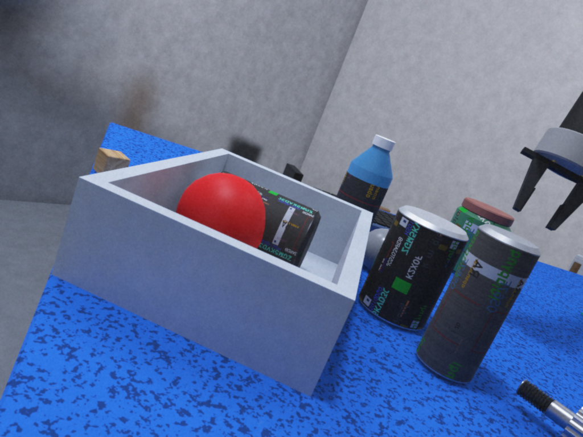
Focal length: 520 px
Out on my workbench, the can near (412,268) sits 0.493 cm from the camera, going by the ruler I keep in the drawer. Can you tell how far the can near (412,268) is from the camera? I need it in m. That 0.493 cm doesn't fit this picture. I'd estimate 0.493 meters.
